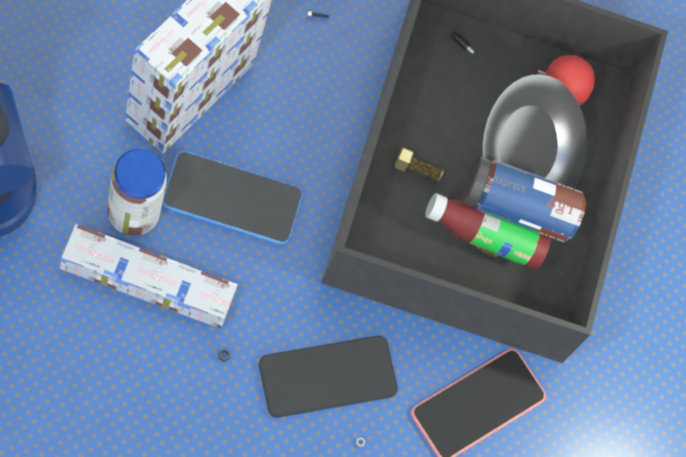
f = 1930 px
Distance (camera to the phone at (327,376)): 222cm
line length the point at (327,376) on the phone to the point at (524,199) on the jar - 30cm
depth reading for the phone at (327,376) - 222cm
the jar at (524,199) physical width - 6cm
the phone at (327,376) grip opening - 7cm
